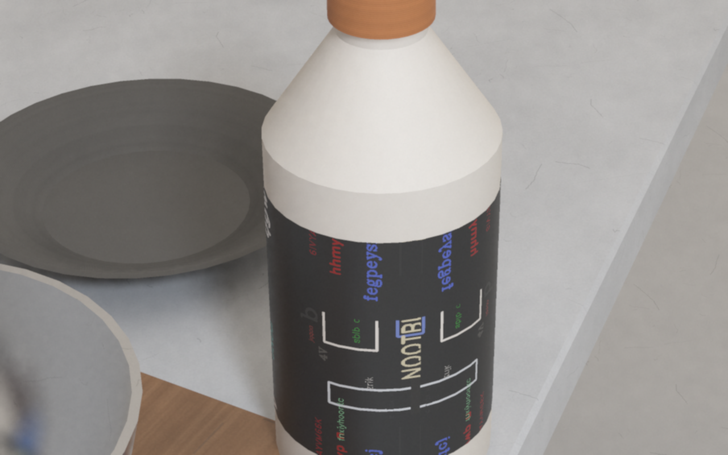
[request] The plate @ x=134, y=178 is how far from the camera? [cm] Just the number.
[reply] 69.7
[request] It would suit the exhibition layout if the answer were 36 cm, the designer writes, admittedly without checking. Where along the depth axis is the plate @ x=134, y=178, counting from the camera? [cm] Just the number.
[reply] 69.7
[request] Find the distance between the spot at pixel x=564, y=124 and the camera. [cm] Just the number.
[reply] 73.7
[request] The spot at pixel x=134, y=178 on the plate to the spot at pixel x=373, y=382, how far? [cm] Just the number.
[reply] 21
